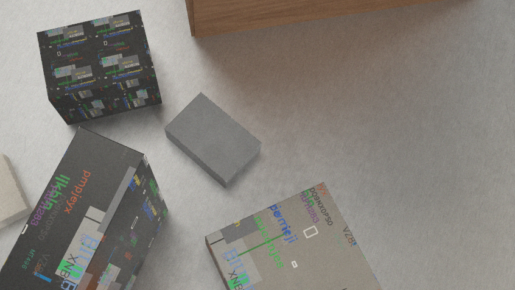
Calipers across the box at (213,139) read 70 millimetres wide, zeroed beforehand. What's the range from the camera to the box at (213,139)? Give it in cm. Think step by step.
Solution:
Physical size = 7.0 cm (as stated)
Edges: (193, 161), (231, 117)
Size in the image = sqrt((231 - 193)**2 + (161 - 117)**2) = 58 px
Focal length ~ 480 px
Depth = focal length * physical size / size in the image = 480 * 7.0 / 58 = 57.9 cm
